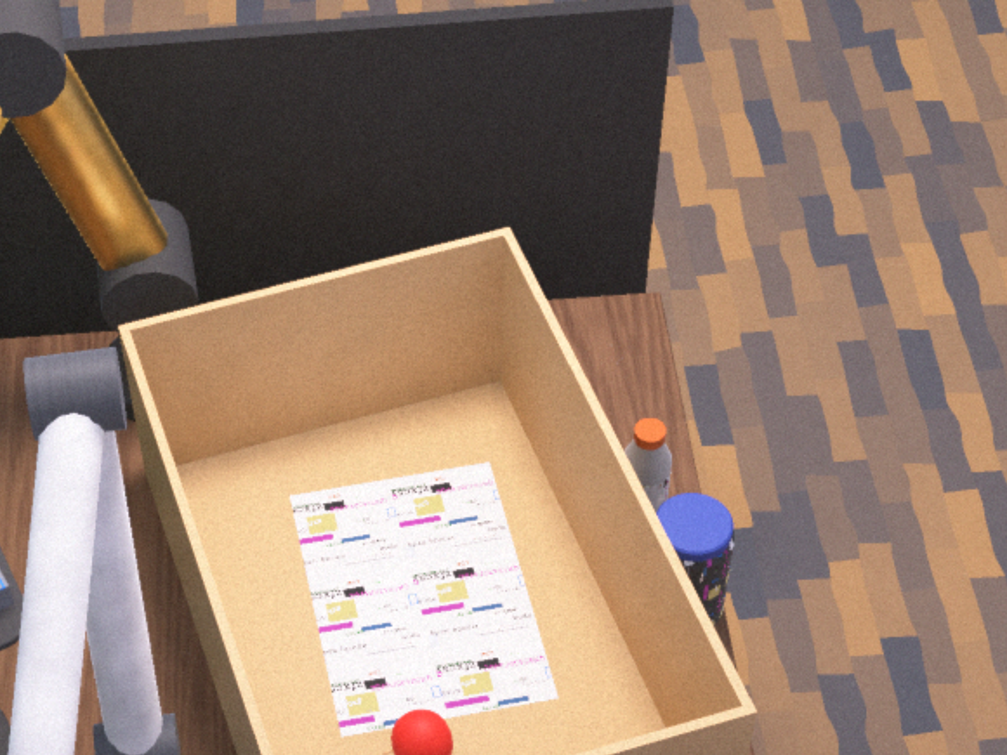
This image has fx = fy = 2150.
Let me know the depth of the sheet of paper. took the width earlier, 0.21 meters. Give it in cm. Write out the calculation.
Physical size = 21.0 cm (from the question)
Edge pixels: (316, 620), (522, 576)
Size in the image = √((522 − 316)² + (620 − 576)²) = 211 px
Distance from the camera = focal length × physical size ÷ size in the image = 2150 × 21.0 ÷ 211 = 214.0 cm
